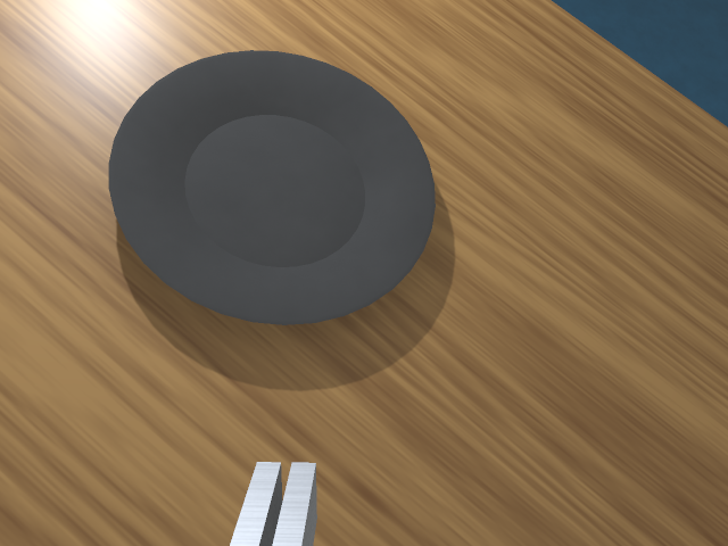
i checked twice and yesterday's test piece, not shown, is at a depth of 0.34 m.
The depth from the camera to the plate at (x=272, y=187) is 0.45 m.
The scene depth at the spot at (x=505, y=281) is 0.46 m.
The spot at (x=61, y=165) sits 0.43 m from the camera.
